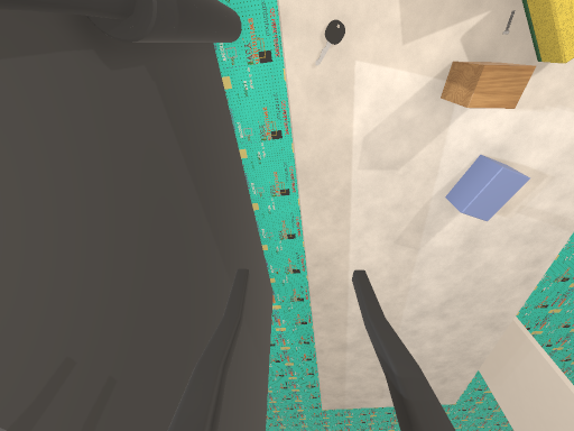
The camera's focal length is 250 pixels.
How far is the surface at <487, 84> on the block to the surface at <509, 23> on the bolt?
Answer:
about 0.093 m
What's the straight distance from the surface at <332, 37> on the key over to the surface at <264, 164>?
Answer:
about 0.771 m
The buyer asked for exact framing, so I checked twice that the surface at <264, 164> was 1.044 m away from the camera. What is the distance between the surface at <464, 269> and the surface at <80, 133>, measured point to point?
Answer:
about 0.702 m
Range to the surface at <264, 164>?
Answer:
1.044 m
